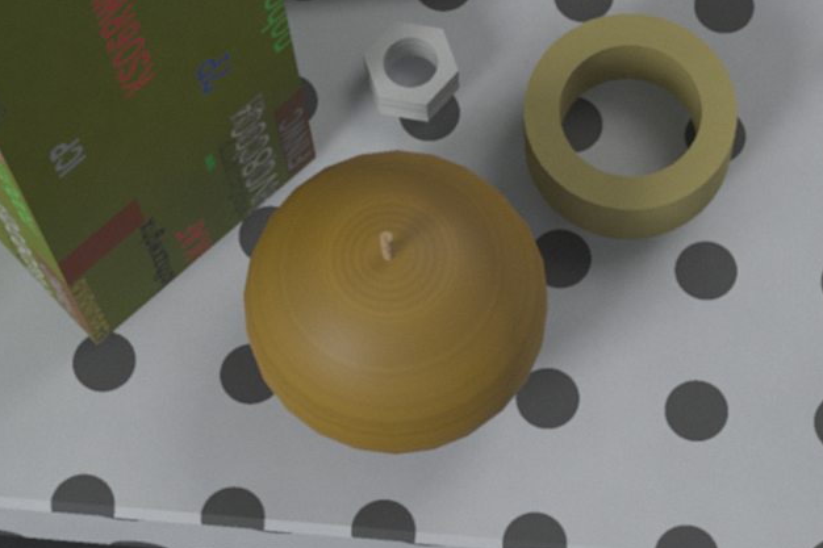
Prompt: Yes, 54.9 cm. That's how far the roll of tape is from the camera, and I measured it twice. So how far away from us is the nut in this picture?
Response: 55.5 cm.

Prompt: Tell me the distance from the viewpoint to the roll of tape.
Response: 54.9 cm.

